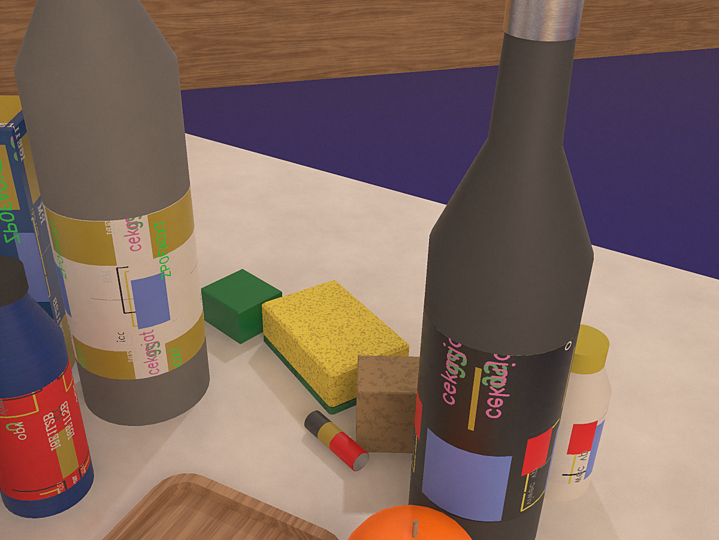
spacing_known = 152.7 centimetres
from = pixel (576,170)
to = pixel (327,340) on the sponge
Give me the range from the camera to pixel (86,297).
About 33.6 centimetres
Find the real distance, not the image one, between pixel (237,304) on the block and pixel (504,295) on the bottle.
About 21.7 centimetres
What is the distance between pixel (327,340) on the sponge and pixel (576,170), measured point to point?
152.7 centimetres
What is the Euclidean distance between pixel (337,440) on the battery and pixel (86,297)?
About 12.8 centimetres
